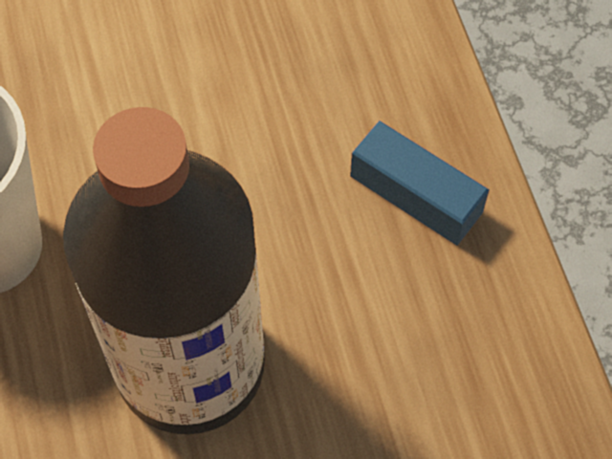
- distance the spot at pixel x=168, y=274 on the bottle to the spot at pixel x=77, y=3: 11.3 in
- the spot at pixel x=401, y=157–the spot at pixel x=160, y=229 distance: 8.1 in
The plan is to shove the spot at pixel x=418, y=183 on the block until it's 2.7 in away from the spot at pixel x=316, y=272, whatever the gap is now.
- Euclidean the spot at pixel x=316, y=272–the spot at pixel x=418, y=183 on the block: 2.6 in
